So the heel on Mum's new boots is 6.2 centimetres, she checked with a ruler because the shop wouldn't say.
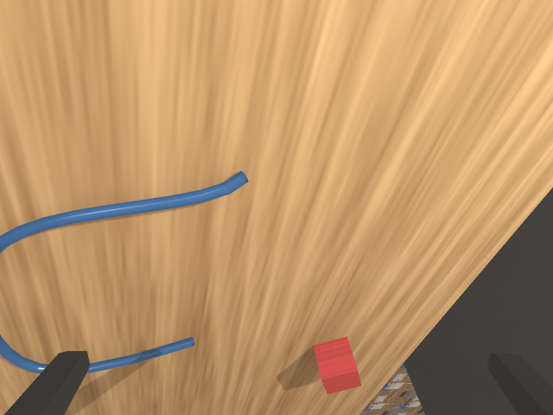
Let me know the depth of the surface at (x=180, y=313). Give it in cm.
23.9 centimetres.

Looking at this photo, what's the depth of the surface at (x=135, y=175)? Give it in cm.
16.7 centimetres.

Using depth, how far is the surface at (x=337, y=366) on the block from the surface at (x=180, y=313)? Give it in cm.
12.5 centimetres.

